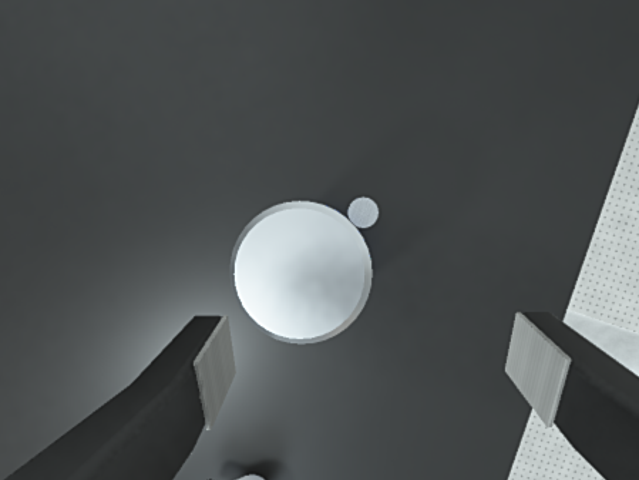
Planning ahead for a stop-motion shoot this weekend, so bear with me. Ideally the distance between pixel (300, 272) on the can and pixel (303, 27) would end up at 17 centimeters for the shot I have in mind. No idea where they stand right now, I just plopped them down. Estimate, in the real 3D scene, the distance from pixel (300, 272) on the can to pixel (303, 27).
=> 22 centimeters
